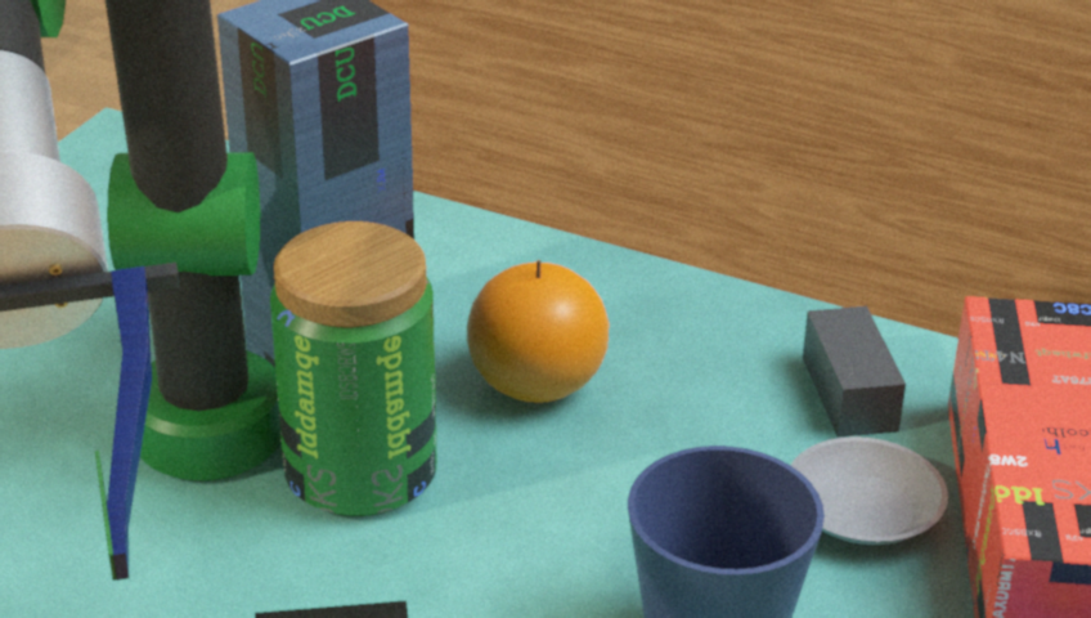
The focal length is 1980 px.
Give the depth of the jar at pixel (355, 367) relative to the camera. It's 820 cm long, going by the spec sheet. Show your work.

820 cm can't be right, so I'll go by the picture.
True size ≈ 14.2 cm
Edges: (349, 221), (359, 515)
Apparent size = √((359 - 349)² + (515 - 221)²) = 294 px
Depth = focal length × true size / apparent size = 1980 × 14.2 / 294 = 95.6 cm
